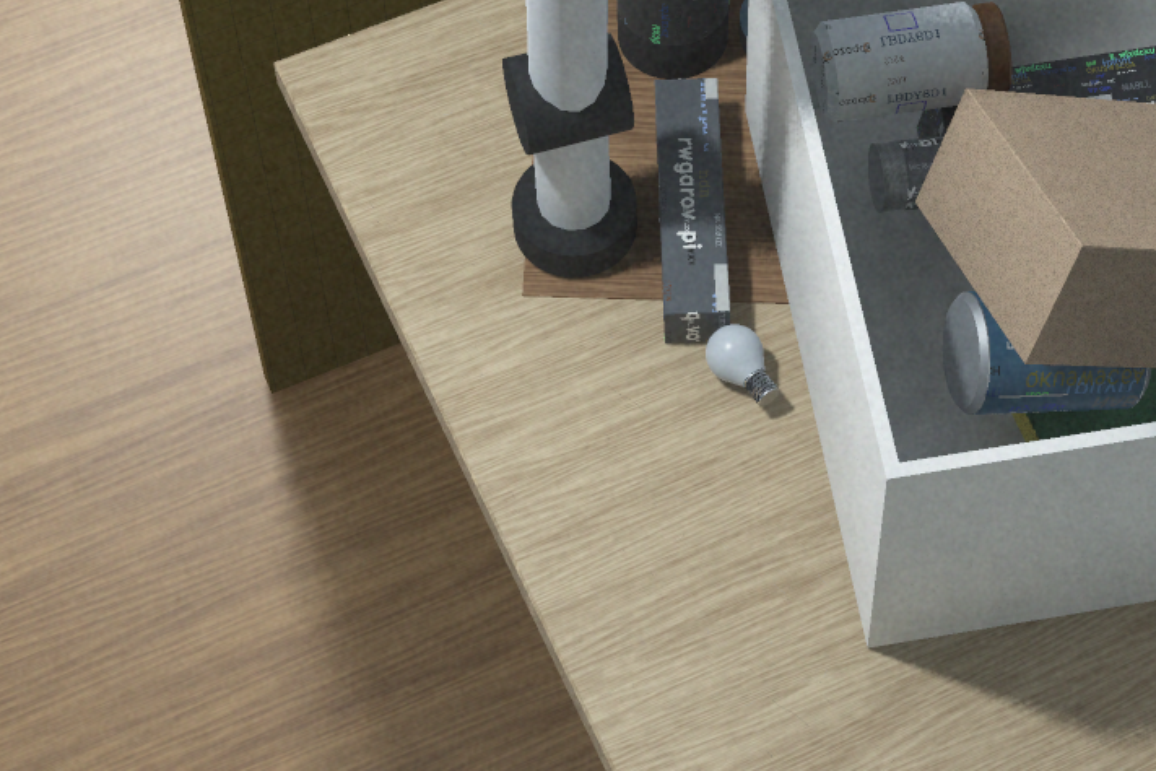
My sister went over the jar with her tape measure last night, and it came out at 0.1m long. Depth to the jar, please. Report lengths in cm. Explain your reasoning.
True size = 10.0 cm (your figure)
Edge pixels: (813, 74), (1008, 46)
Apparent size = √((1008 − 813)² + (74 − 46)²) = 197 px
Focal length ≈ 3140 px
Depth = focal length × true size ÷ apparent size = 3140 × 10.0 ÷ 197 = 159.4 cm
